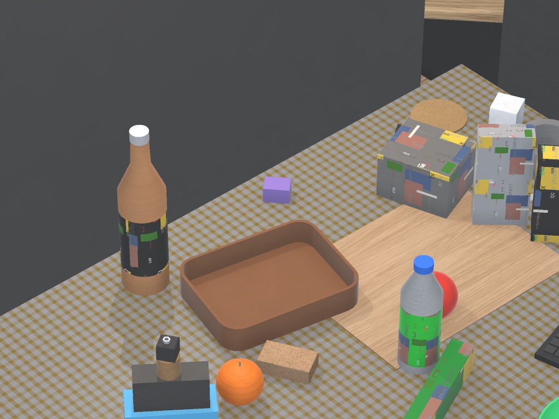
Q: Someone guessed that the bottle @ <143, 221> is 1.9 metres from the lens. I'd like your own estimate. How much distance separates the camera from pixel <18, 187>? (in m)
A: 3.6 metres.
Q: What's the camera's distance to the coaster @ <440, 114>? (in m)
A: 4 metres.
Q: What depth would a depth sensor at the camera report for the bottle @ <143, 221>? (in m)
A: 3.5 metres.
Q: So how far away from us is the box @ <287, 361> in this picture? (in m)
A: 3.5 metres.
